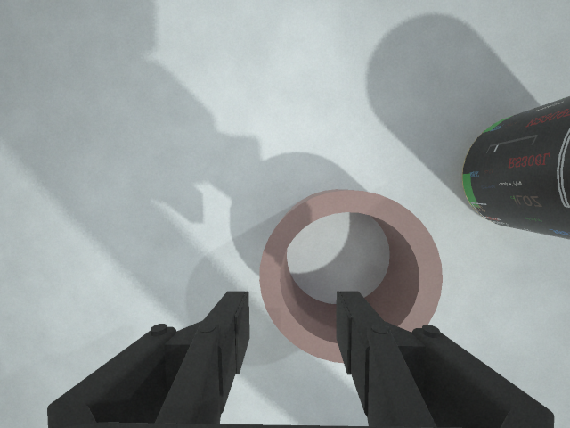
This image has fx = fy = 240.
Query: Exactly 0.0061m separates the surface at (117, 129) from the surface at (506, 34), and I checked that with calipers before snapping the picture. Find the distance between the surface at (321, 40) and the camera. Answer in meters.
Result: about 0.167m
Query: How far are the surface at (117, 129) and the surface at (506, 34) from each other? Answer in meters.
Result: I think there's been a mix-up: it looks like 0.277m, not 0.0061m.
